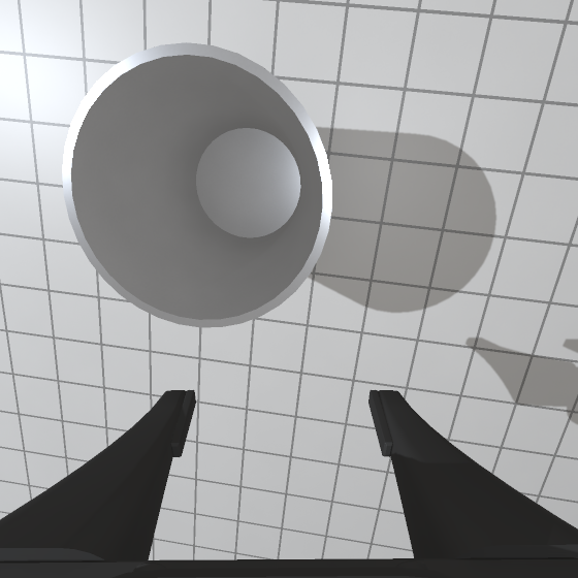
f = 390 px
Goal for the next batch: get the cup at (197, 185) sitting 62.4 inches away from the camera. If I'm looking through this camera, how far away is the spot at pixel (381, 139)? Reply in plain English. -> About 7.7 inches.
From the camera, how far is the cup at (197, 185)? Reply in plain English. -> Somewhere near 8.2 inches.
